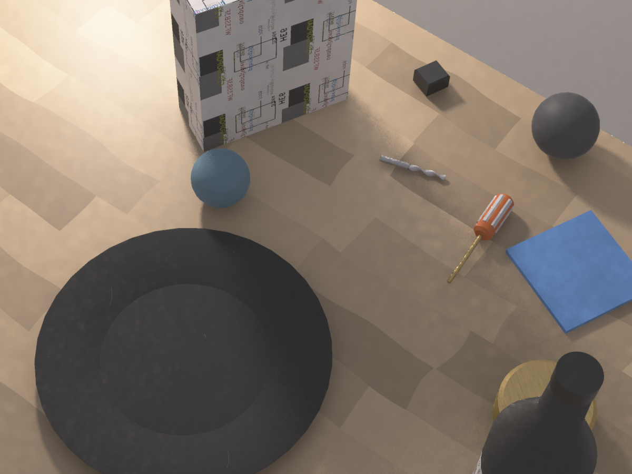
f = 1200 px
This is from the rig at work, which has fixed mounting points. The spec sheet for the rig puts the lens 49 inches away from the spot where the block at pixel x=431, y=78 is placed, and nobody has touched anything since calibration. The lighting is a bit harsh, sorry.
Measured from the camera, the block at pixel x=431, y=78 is 49 inches away.
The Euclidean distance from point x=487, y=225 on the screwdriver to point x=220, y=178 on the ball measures 10 inches.
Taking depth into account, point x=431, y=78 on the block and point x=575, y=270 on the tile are 10 inches apart.
